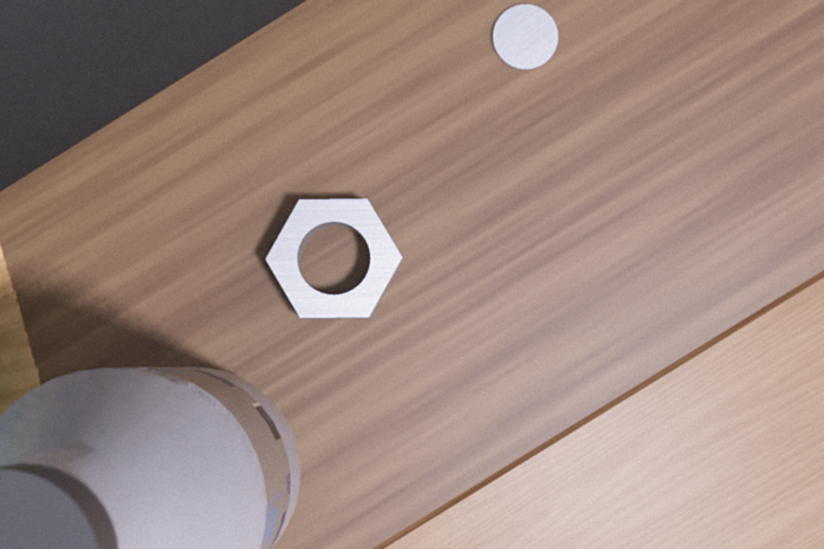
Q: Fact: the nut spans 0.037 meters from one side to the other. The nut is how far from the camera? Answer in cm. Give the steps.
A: Real size = 3.7 cm, as given
Endpoints: (284, 289), (384, 229)
Size in the image = √((384 − 284)² + (289 − 229)²) = 117 px
Focal length ≈ 1770 px
Depth = focal length × real size ÷ size in the image = 1770 × 3.7 ÷ 117 = 56.0 cm
